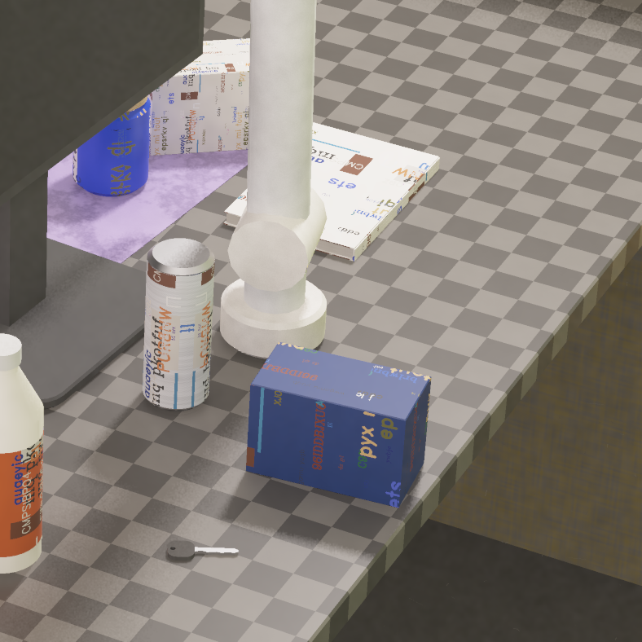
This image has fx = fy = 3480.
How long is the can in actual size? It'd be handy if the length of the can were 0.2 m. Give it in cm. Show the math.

Depth ≈ 274.6 cm
Opposite edges: (174, 411), (181, 238)
Apparent size = √((181 − 174)² + (411 − 238)²) = 173 px
True size = depth × apparent size / focal length = 274.6 × 173 / 3480 = 13.7 cm
